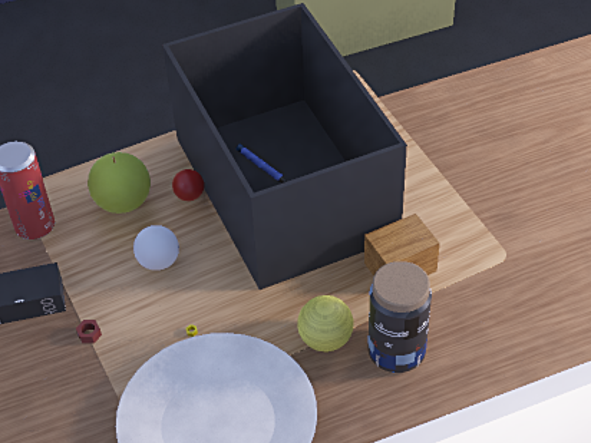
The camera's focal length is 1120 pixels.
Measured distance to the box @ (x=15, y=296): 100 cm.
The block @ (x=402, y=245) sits 101 cm from the camera.
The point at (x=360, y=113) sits 104 cm from the camera.
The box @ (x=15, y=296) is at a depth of 100 cm.
